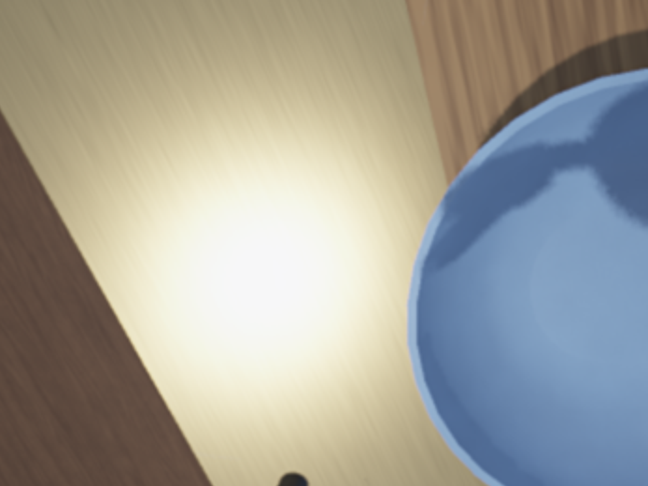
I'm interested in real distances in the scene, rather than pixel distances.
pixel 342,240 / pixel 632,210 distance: 4.3 inches
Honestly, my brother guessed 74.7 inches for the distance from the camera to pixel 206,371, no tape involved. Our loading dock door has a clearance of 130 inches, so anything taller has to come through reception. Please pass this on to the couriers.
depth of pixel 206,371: 10.3 inches
